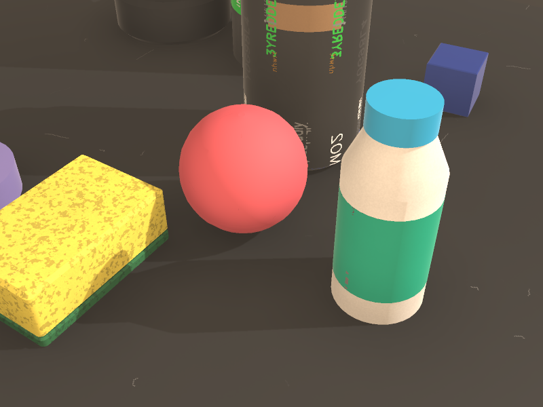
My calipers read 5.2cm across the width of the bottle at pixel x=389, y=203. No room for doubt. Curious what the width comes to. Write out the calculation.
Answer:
Physical size ≈ 5.2 cm (from the question)
So the width is 5.2 cm.
